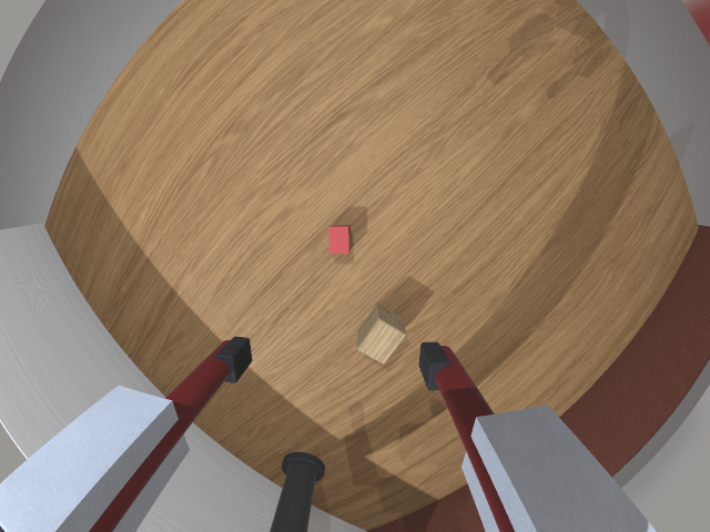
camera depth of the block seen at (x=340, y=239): 14.8 inches
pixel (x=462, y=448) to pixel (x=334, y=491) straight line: 12 inches
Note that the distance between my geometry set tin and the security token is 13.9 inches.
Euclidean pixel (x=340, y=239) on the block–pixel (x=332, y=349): 7.1 inches
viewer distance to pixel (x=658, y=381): 12.1 inches
